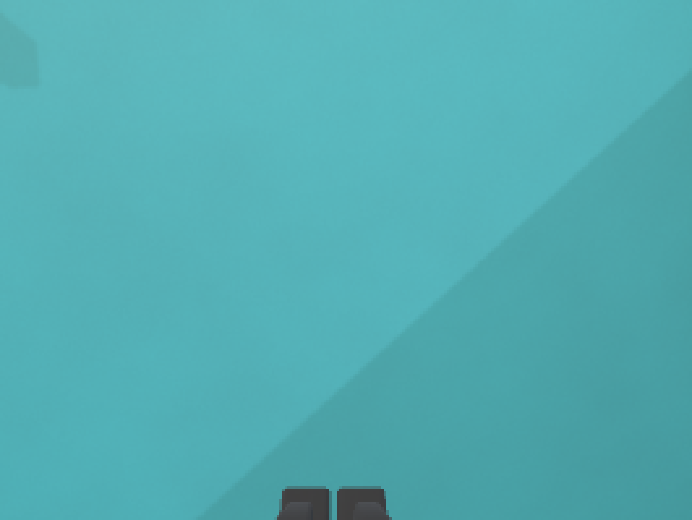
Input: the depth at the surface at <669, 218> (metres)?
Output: about 0.222 metres
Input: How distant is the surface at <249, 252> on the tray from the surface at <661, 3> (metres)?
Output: about 0.096 metres
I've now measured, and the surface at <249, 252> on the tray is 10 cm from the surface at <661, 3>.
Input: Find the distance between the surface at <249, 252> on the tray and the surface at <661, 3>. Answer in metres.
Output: 0.1 metres
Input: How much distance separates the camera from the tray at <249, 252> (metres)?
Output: about 0.228 metres
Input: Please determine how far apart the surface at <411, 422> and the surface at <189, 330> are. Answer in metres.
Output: about 0.056 metres
